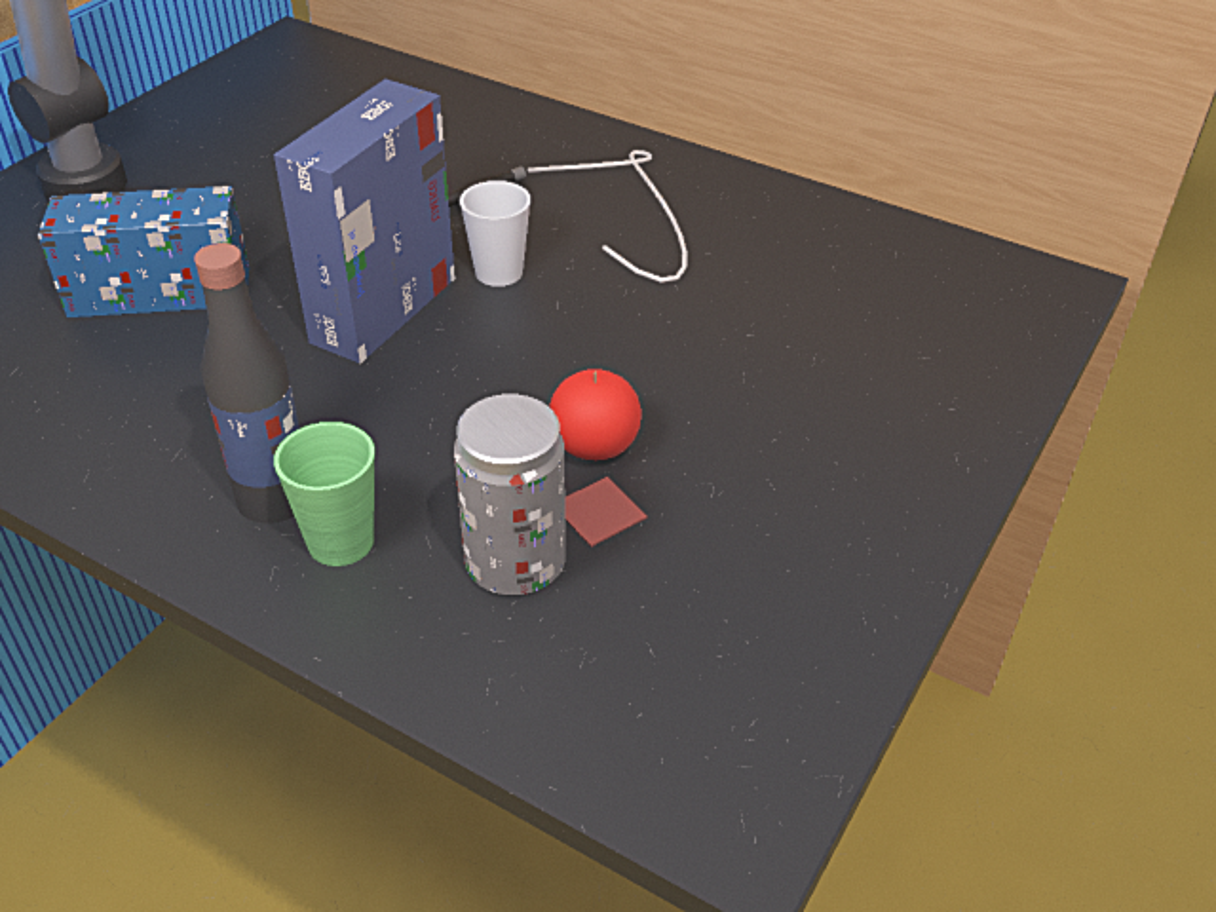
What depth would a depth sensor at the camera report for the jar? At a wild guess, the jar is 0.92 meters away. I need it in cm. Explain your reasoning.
True size ≈ 7.3 cm
Edges: (459, 495), (564, 492)
Size in the image = sqrt((564 - 459)^2 + (495 - 492)^2) = 105 px
Focal length ≈ 1270 px
Distance from the camera = focal length * true size / size in the image = 1270 * 7.3 / 105 = 88.3 cm
